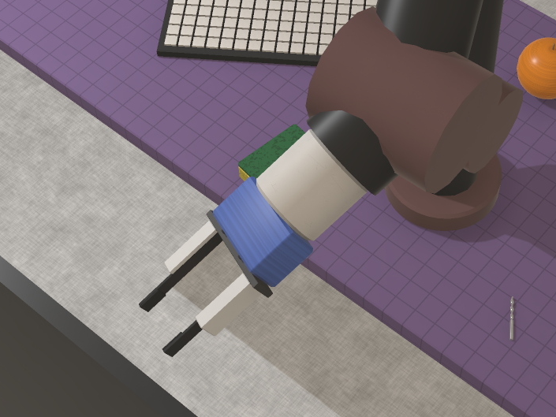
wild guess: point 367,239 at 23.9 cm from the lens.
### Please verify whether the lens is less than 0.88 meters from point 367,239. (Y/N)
N

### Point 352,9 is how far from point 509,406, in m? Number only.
0.599

